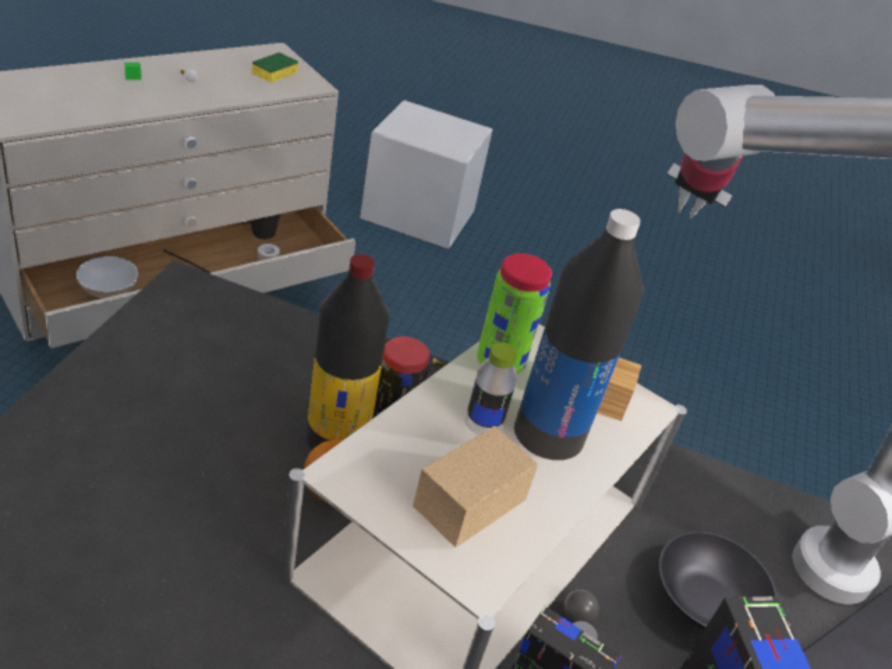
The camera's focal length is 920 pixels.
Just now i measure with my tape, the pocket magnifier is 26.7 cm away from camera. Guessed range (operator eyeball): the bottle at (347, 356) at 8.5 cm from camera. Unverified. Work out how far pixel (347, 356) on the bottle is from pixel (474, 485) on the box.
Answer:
28.6 cm
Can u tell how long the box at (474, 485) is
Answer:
12.5 cm
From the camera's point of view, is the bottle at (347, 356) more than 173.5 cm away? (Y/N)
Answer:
N
